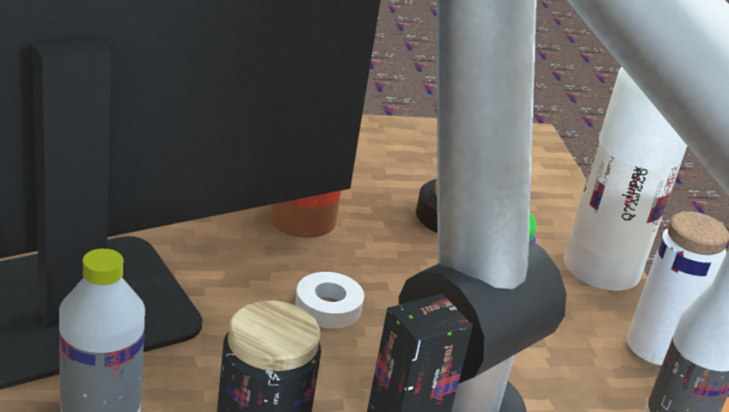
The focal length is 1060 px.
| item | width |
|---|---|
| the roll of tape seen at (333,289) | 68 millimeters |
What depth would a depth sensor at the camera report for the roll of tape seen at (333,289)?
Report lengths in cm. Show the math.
Actual size = 6.8 cm (your figure)
Endpoints: (296, 295), (362, 304)
Size in pixels = √((362 − 296)² + (304 − 295)²) = 67 px
Distance = focal length × actual size ÷ size in pixels = 1060 × 6.8 ÷ 67 = 107.6 cm
